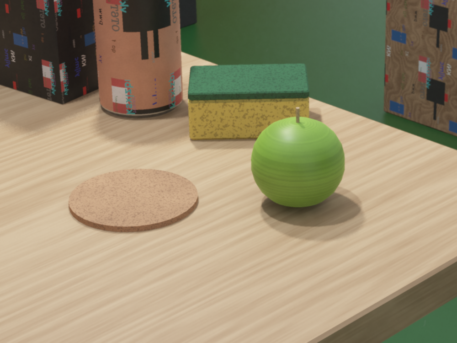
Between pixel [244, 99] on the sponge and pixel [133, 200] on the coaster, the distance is 5.2 inches.
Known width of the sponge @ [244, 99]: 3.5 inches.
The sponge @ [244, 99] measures 3.5 inches across.
